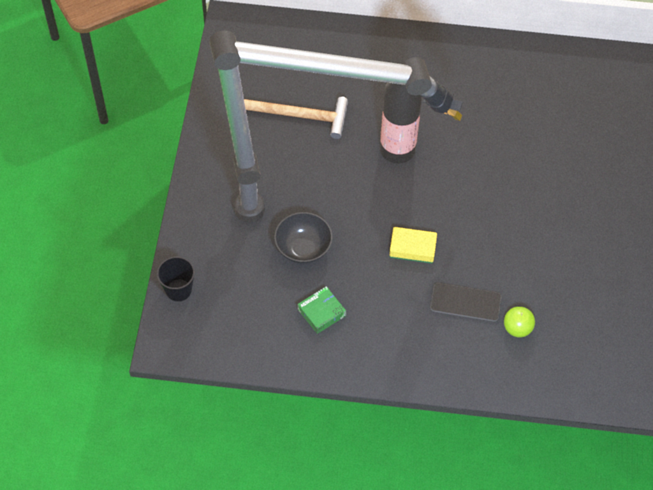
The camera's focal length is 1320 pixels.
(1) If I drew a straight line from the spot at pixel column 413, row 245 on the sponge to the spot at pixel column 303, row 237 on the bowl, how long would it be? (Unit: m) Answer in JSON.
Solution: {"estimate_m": 0.26}
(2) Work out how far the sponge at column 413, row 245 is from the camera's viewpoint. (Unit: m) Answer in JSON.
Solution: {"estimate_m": 3.06}
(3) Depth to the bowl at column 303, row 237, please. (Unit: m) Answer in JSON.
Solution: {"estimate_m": 3.1}
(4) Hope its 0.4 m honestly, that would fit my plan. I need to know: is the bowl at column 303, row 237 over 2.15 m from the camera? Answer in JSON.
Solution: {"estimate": true}
